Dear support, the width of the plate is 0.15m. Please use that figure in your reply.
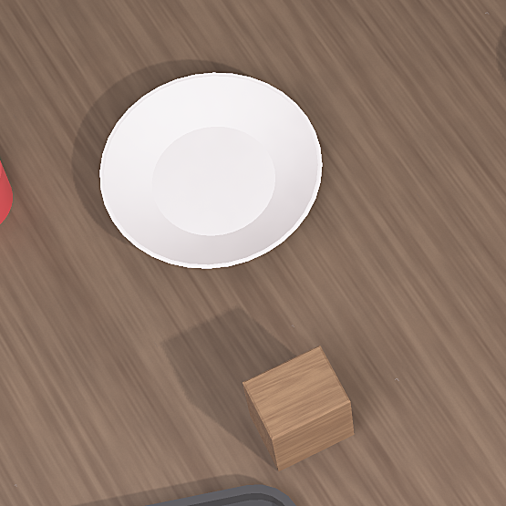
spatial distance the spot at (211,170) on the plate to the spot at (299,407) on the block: 0.22m
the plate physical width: 0.15m
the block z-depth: 1.22m
